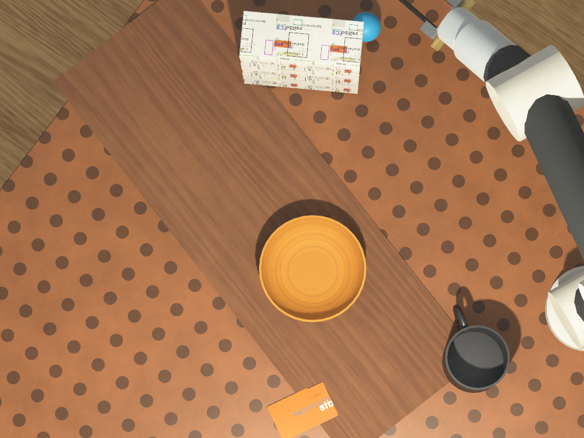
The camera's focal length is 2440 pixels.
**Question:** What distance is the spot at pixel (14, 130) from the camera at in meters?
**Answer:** approx. 4.35 metres

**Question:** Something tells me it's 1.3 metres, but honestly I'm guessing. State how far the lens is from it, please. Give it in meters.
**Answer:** approx. 4.35 metres

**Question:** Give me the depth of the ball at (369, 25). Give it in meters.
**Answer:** approx. 3.47 metres

